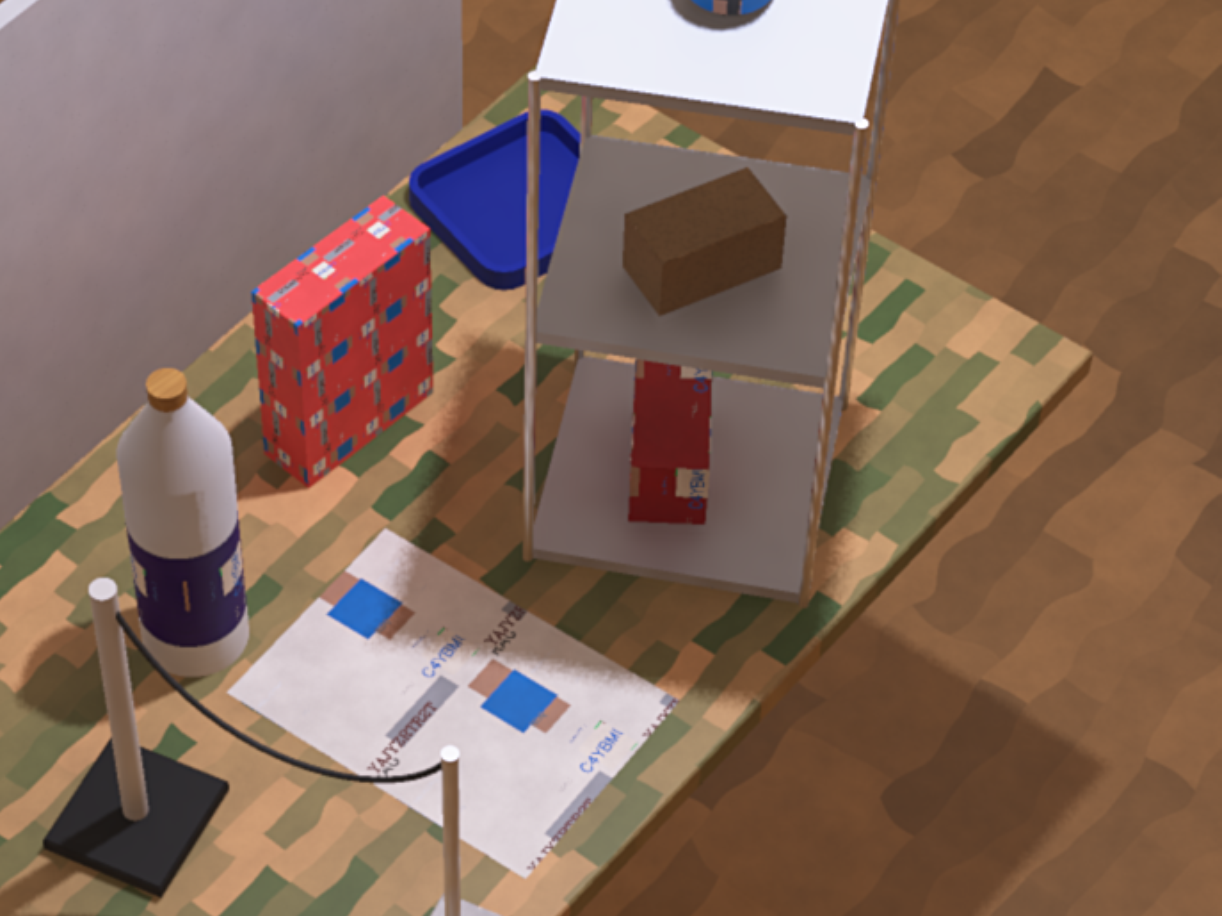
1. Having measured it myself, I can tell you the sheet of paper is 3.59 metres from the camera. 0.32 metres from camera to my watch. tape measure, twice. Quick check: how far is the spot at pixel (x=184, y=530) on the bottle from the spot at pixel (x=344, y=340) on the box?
~0.35 metres.
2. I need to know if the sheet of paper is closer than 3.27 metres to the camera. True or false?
False.
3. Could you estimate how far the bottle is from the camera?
~3.41 metres.
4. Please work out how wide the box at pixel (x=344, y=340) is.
~0.23 metres.
